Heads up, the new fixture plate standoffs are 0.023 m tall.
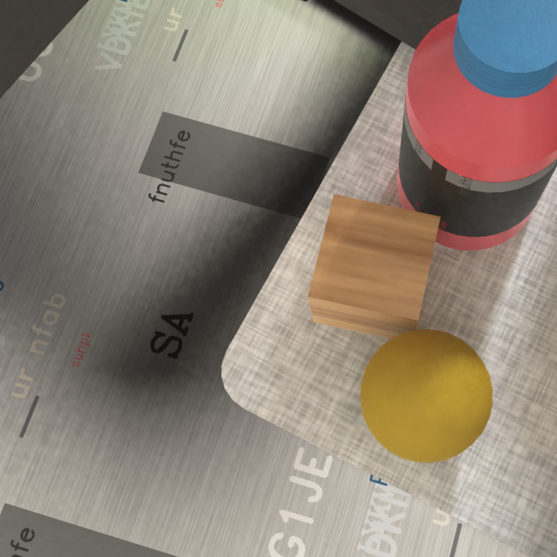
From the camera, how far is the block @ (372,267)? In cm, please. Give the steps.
Real size ≈ 3.6 cm
Opposite edges: (317, 257), (426, 280)
Apparent size = sqrt((426 - 317)^2 + (280 - 257)^2) = 111 px
Focal length ≈ 870 px
Distance from the camera = focal length * real size / apparent size = 870 * 3.6 / 111 = 28.2 cm
